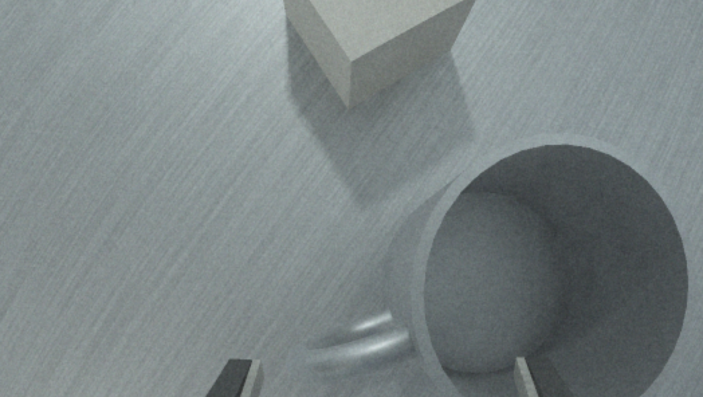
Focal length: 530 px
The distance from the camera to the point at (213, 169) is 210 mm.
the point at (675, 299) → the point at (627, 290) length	28 mm.
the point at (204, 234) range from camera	207 mm.
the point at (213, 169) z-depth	210 mm.
